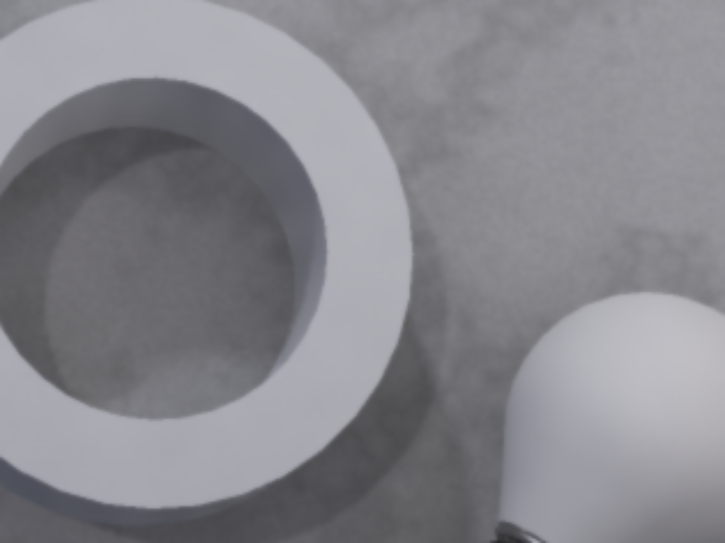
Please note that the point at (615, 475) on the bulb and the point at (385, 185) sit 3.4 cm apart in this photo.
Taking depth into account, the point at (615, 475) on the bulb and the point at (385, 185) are 3.4 cm apart.
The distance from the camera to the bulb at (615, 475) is 22.7 cm.
